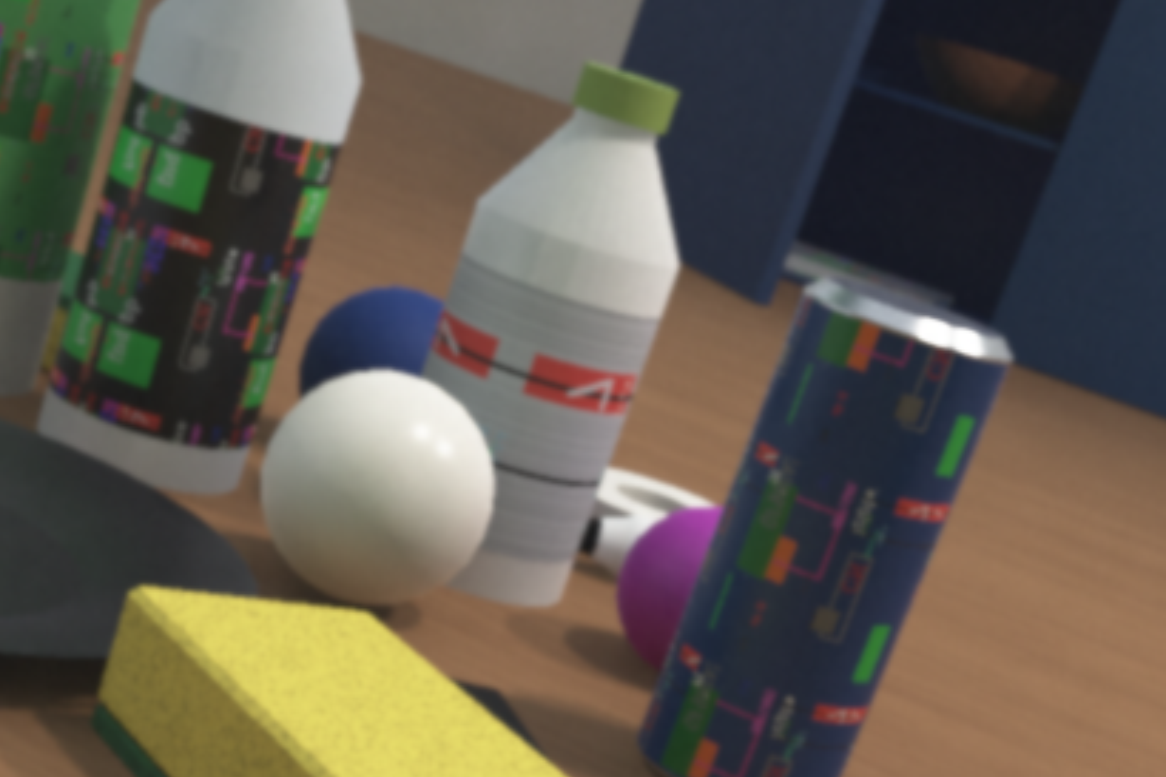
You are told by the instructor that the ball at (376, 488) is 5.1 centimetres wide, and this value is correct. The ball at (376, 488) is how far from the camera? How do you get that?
Actual size ≈ 5.1 cm (given)
Edges: (263, 488), (493, 488)
Size in pixels = 493 − 263 = 230 px
Focal length ≈ 2200 px
Distance from the camera = focal length × actual size / size in pixels = 2200 × 5.1 / 230 = 48.8 cm
